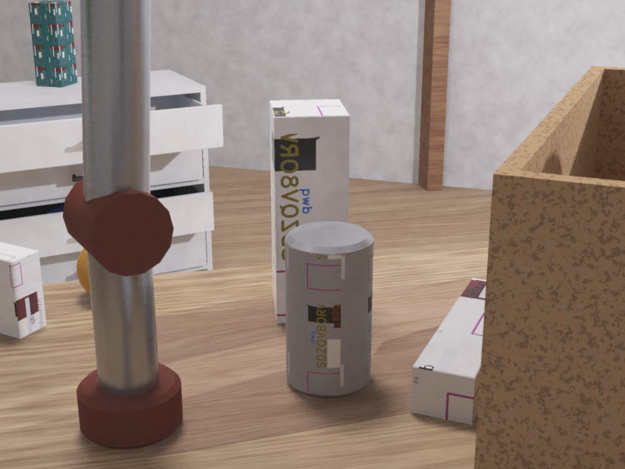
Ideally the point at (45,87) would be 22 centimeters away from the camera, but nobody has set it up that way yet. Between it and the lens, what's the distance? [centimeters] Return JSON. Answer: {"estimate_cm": 221.9}
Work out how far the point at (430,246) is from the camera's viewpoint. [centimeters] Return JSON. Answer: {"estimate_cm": 287.3}
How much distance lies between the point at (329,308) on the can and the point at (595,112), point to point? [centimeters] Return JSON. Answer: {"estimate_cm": 29.2}
